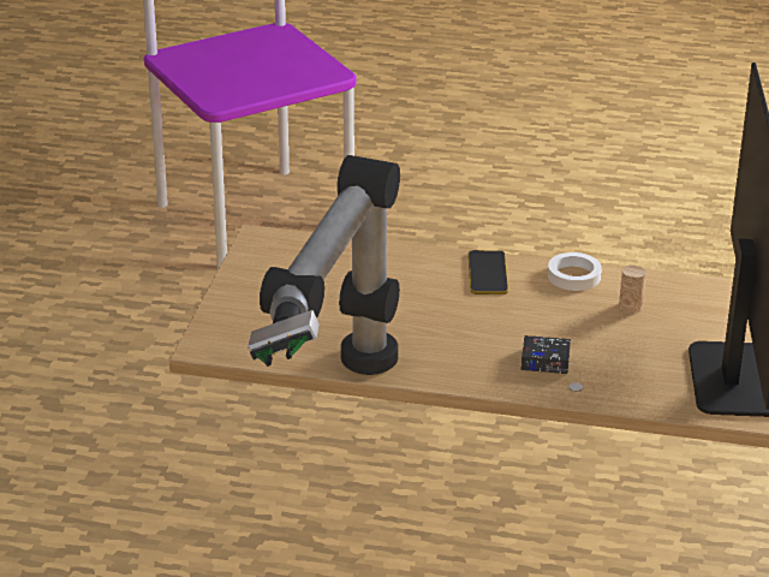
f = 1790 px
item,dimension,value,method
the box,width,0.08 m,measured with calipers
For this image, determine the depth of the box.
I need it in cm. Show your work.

Actual size = 8.0 cm, as given
Opposite edges: (523, 352), (568, 356)
Size in the image = sqrt((568 - 523)^2 + (356 - 352)^2) = 45 px
Distance from the camera = focal length * actual size / size in the image = 1790 * 8.0 / 45 = 318.2 cm
